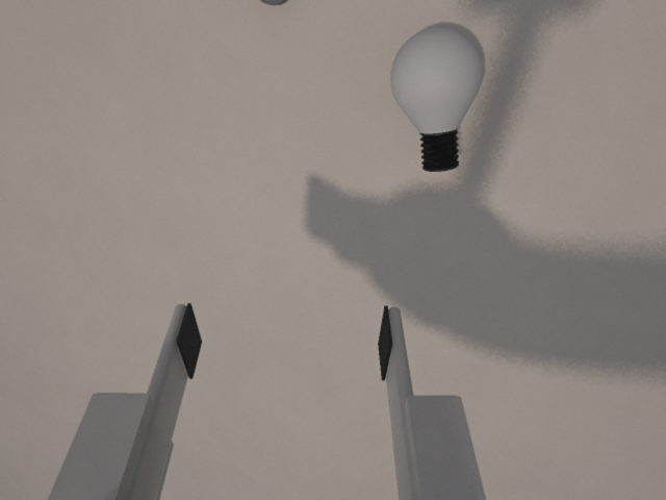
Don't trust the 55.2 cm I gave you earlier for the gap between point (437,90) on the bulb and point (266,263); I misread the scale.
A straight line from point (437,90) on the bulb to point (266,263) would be 15.5 cm long.
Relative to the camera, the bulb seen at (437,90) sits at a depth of 17 cm.
